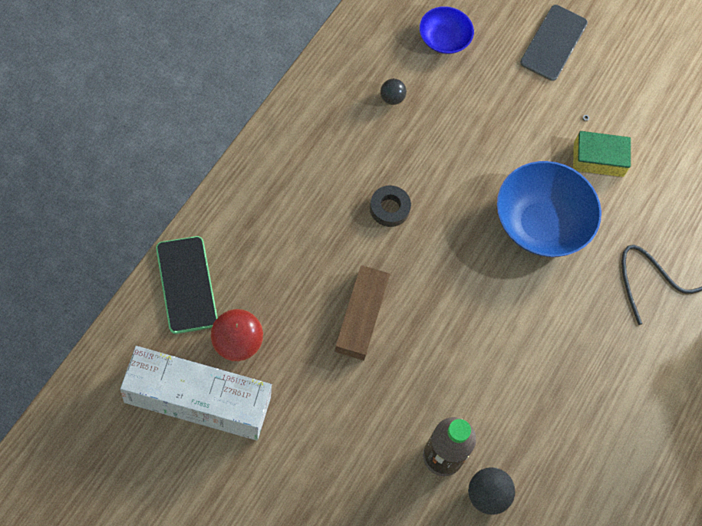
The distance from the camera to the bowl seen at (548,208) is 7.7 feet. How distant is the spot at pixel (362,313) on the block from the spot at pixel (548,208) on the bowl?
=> 1.5 feet
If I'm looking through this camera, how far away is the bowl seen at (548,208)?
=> 7.7 feet
